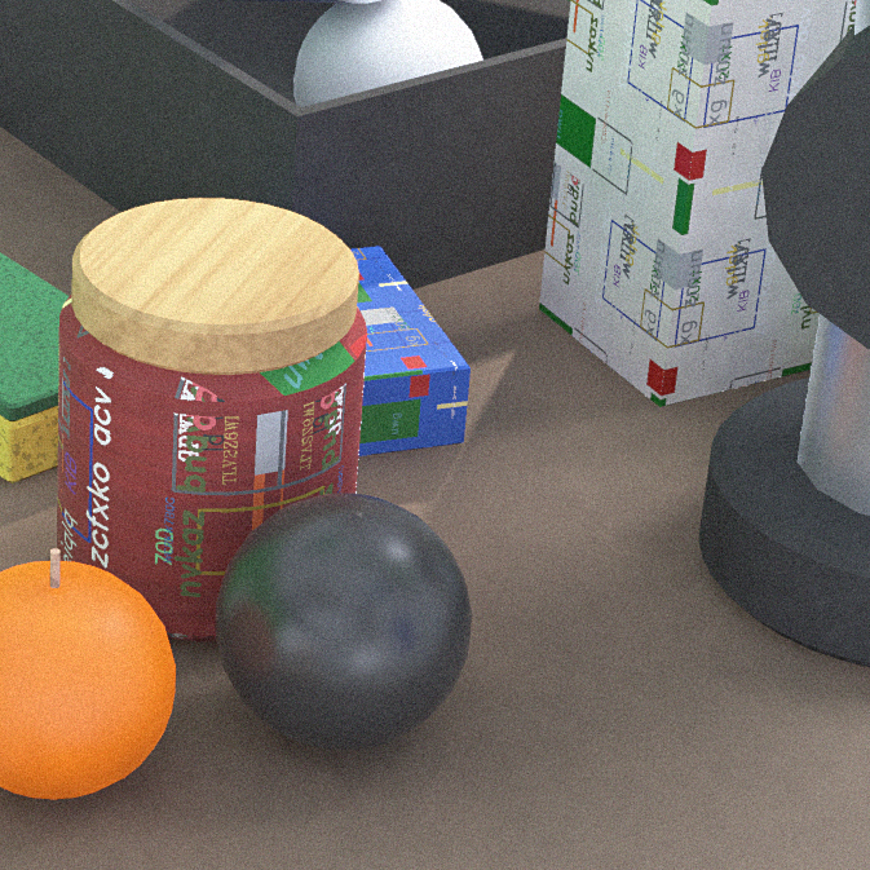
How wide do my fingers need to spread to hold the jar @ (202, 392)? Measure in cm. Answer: 8.2
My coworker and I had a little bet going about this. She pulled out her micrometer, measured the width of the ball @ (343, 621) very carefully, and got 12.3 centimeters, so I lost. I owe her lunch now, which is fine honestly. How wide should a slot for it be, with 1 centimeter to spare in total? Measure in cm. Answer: 13.3
